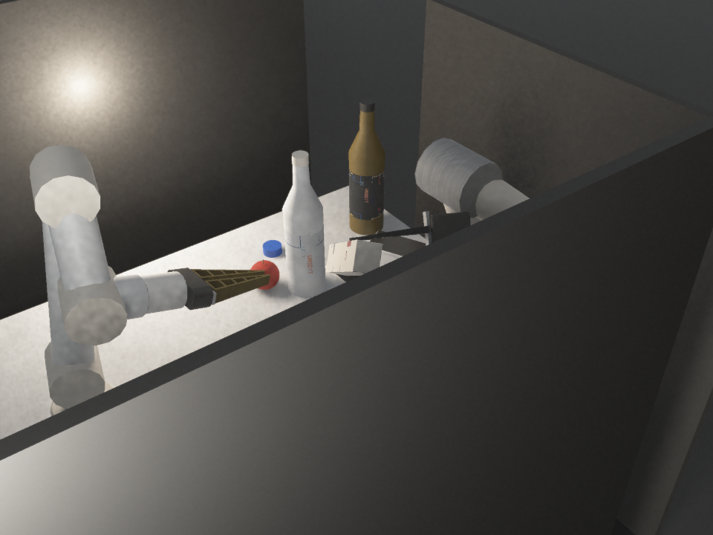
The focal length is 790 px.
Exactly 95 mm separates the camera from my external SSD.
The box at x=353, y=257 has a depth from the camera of 1132 mm.
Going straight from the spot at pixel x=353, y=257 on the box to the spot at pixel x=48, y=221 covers 416 mm.
